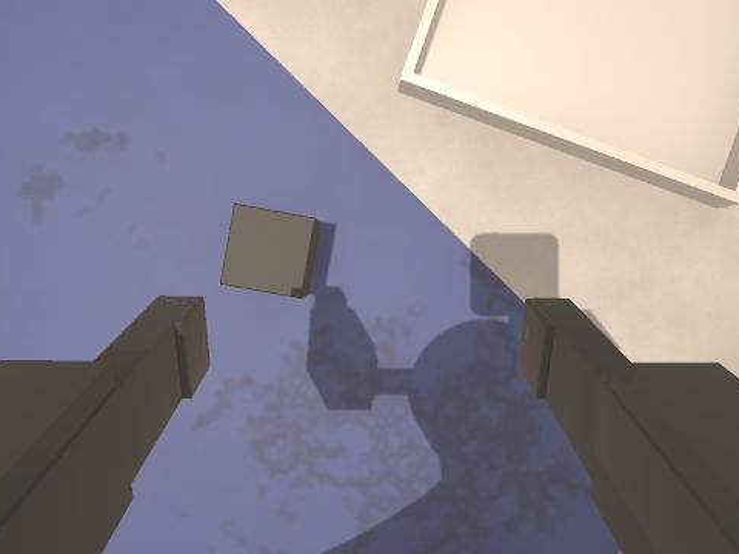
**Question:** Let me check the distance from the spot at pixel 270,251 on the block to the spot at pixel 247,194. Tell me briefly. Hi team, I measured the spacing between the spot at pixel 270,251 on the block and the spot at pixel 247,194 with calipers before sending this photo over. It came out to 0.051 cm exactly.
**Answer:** About 0.051 metres, going by the photo. Is 0.051 cm a typo?

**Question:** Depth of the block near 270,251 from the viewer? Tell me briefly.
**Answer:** Roughly 0.244 metres.

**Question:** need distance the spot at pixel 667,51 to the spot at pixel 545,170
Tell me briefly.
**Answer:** Estimated: 0.087 metres.

